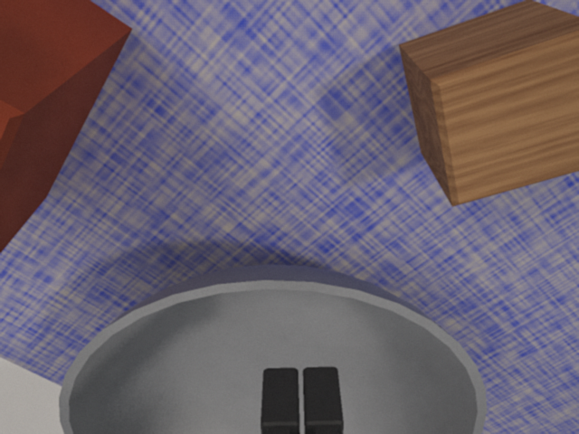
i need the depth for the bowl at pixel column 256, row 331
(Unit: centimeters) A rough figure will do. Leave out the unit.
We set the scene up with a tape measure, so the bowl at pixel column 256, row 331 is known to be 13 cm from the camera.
13
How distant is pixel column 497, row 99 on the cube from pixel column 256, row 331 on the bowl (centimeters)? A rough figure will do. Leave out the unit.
9
